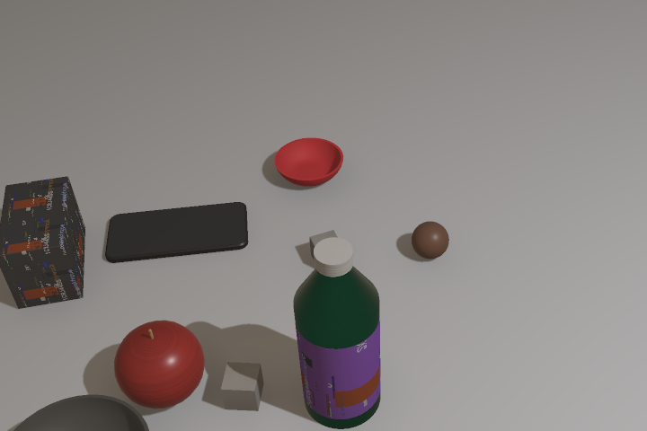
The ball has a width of 3.9 centimeters.
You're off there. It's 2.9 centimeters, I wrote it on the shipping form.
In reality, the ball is 2.9 centimeters wide.
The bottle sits 48.4 centimeters from the camera.
